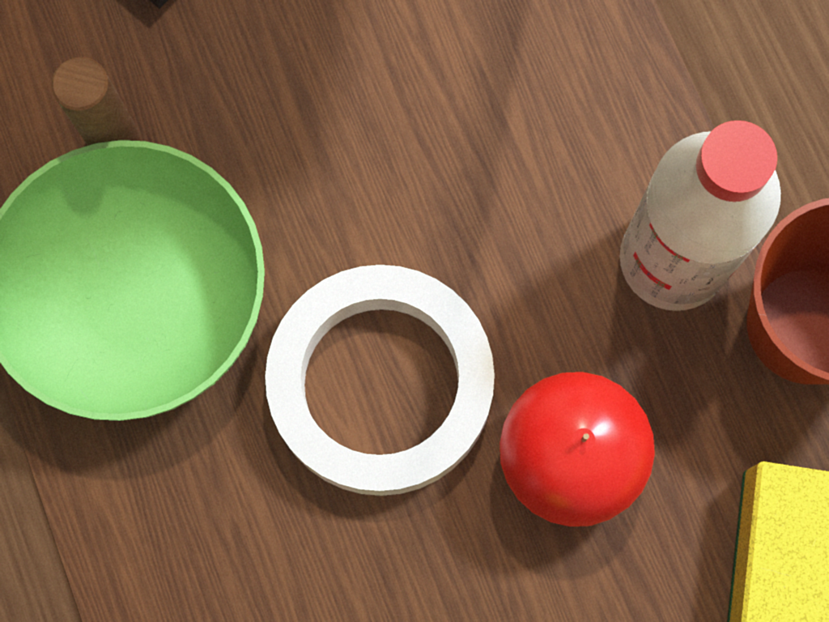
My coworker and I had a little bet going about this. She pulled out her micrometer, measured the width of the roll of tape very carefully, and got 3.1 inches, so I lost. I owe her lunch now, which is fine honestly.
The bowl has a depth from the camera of 20.7 inches.
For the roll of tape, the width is 3.1 inches.
